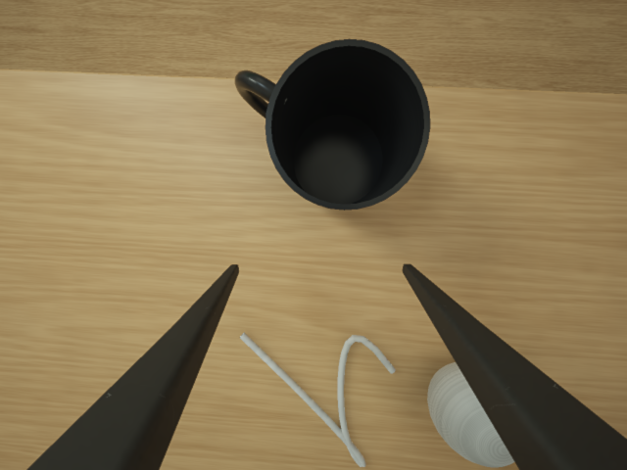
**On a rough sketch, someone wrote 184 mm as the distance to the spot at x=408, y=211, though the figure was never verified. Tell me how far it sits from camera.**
approximately 214 mm

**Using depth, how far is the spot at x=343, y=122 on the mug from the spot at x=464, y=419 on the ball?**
approximately 236 mm

